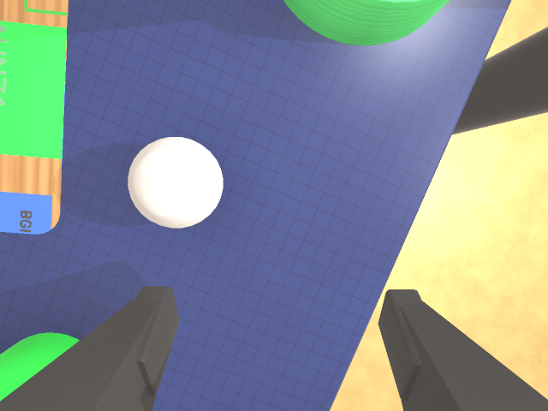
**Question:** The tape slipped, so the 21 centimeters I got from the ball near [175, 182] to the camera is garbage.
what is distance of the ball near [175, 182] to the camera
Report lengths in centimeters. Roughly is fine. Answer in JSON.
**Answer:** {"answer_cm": 15}

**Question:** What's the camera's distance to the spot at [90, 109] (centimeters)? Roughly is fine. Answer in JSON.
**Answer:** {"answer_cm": 19}

